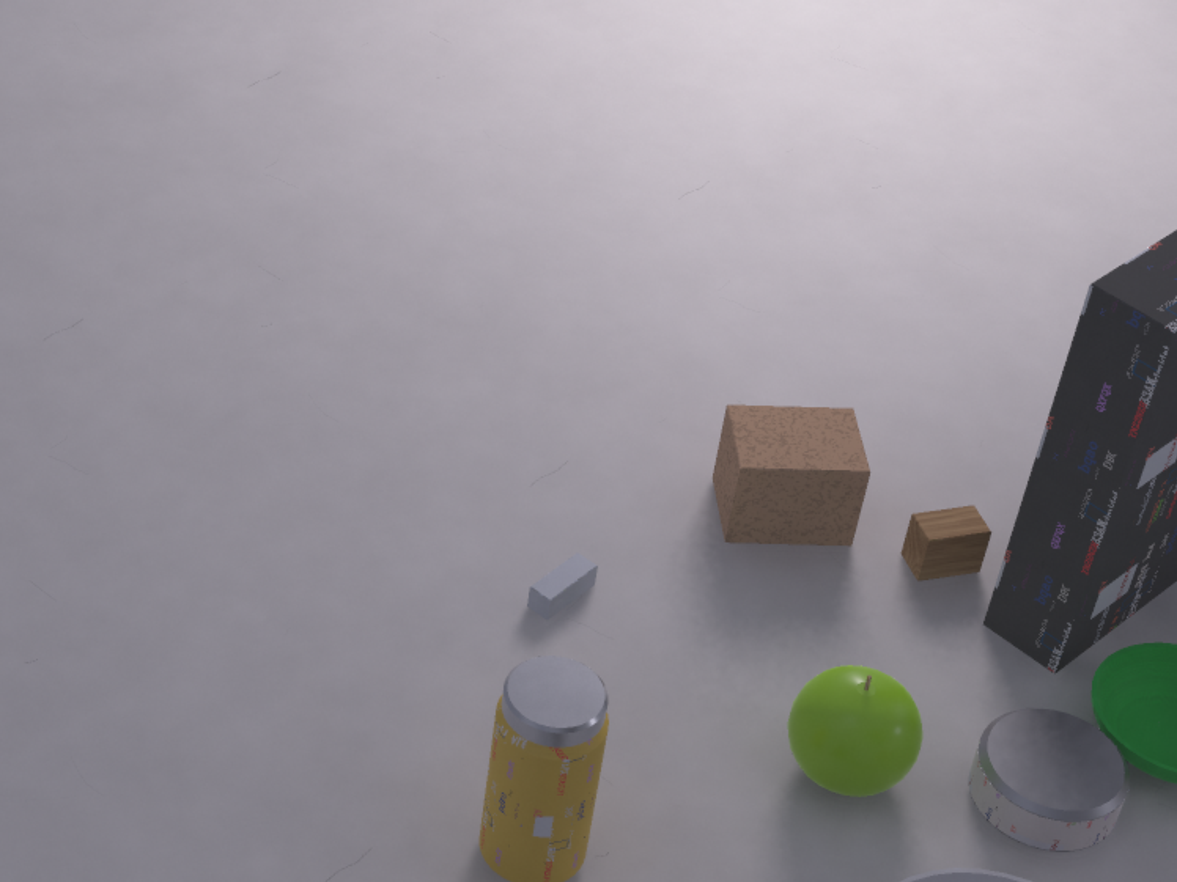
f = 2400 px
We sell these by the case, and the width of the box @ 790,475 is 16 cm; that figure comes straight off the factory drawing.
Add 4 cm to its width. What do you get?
20 cm
